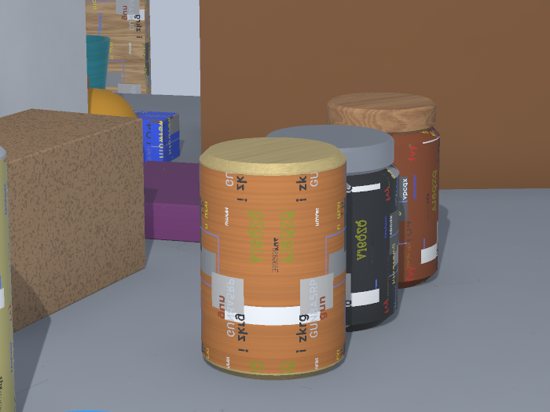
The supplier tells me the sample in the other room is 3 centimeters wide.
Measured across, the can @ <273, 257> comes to 7 centimeters.
